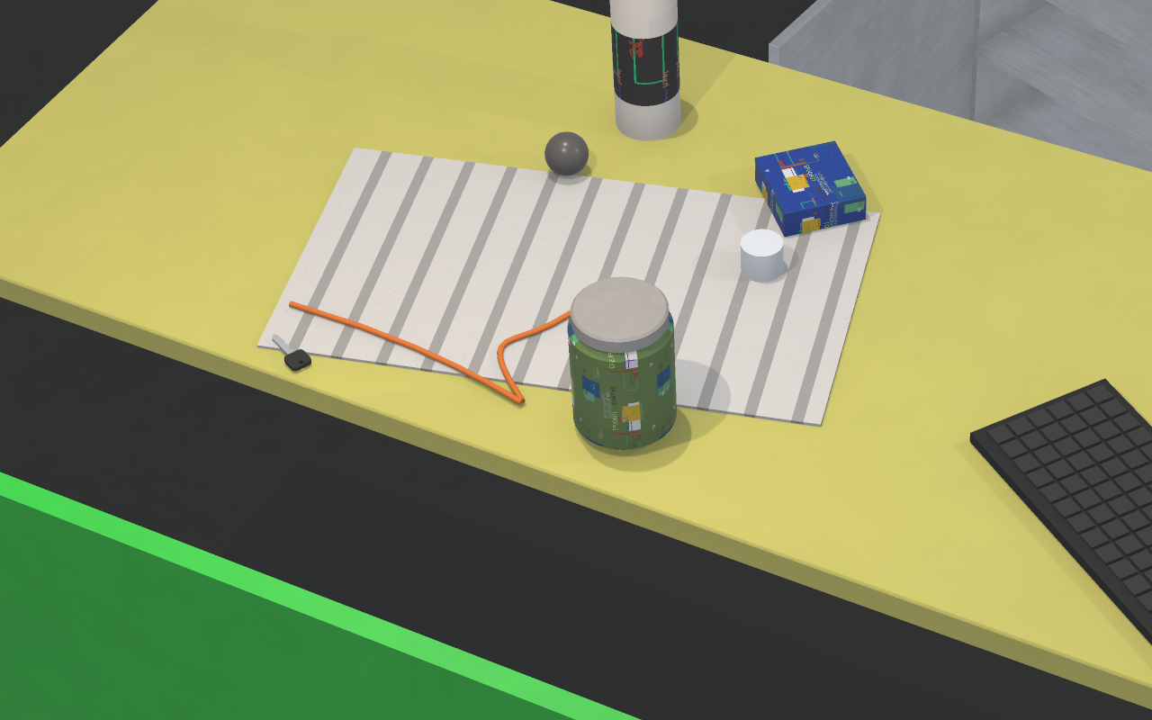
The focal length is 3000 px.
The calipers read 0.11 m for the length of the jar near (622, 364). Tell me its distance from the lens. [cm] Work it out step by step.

Physical size ≈ 11.0 cm (given)
Opposite edges: (618, 277), (625, 449)
Size in pixels = √((625 − 618)² + (449 − 277)²) = 172 px
Distance from the camera = focal length × physical size / size in pixels = 3000 × 11.0 / 172 = 191.9 cm
